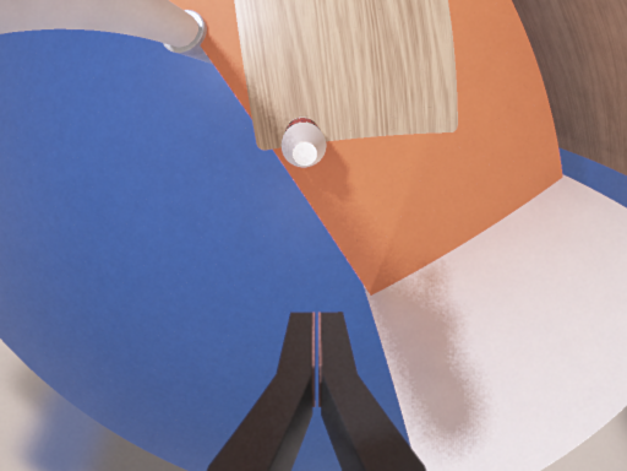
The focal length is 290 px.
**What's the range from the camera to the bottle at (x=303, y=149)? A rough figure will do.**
14 inches.

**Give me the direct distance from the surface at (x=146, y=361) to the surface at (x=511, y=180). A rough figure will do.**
97 inches.

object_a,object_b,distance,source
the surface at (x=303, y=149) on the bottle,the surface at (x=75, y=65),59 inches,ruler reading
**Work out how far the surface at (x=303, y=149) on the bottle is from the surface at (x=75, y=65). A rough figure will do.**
59 inches.

